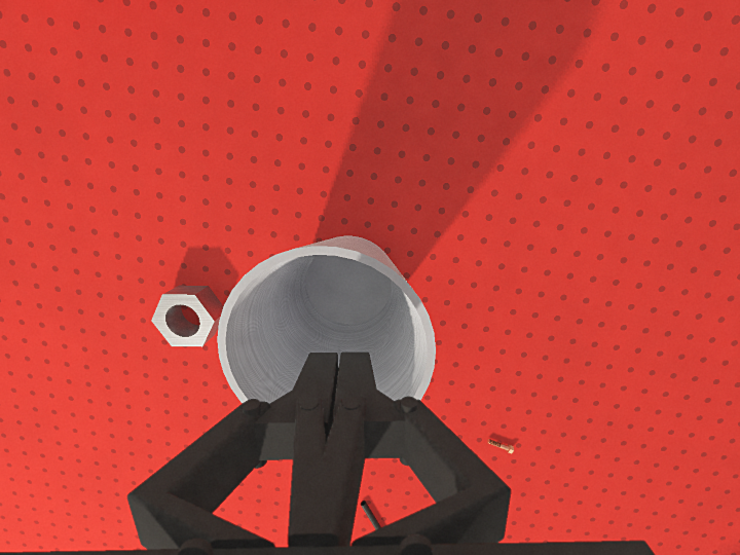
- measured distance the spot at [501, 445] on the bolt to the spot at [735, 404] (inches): 5.7
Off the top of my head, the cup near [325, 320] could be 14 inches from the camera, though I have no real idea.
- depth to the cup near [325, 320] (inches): 8.5
